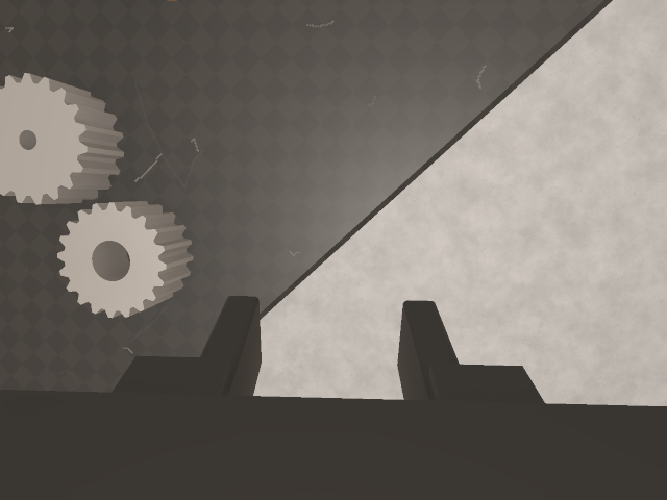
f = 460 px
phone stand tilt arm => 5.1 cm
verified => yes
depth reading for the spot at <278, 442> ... 5.8 cm
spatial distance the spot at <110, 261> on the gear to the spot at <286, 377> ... 100.2 cm
